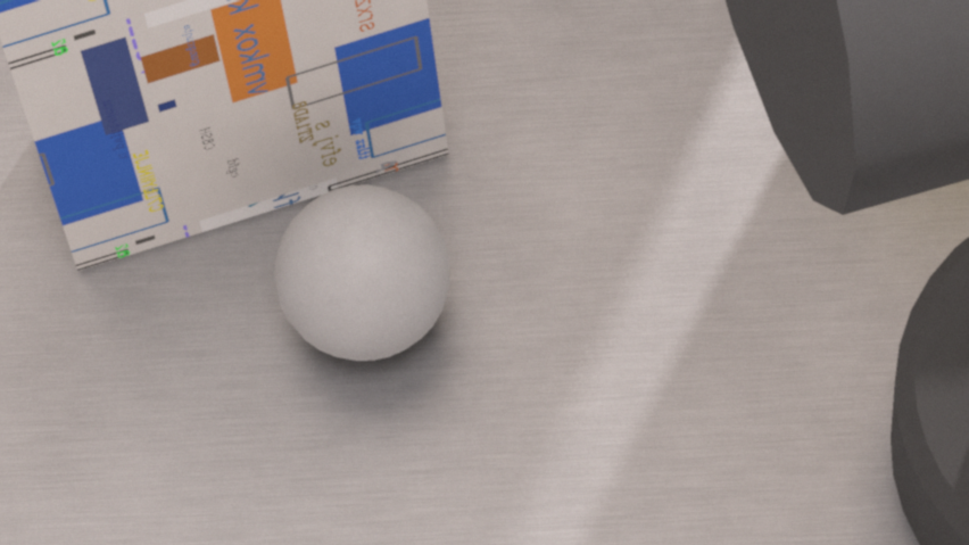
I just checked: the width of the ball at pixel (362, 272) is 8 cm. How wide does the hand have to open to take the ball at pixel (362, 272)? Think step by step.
Actual size = 8.0 cm (from the question)
Answer: 8.0 cm
